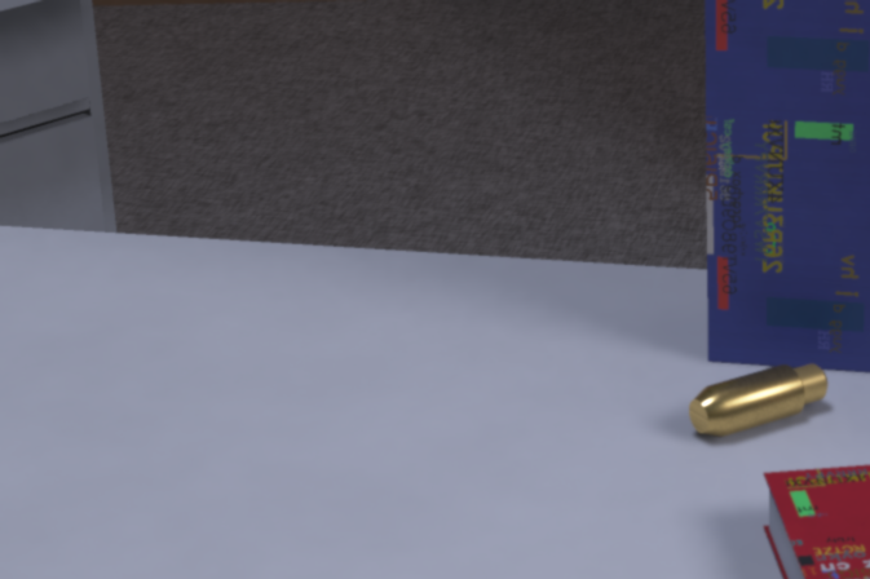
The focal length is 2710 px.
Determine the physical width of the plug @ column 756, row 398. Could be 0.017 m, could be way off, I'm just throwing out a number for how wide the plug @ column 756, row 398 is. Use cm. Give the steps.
Distance from the camera ≈ 97.6 cm
Edges: (751, 374), (765, 423)
Apparent span = sqrt((765 - 751)^2 + (423 - 374)^2) = 51 px
Actual span = distance from the camera * apparent span / focal length = 97.6 * 51 / 2710 = 1.8 cm
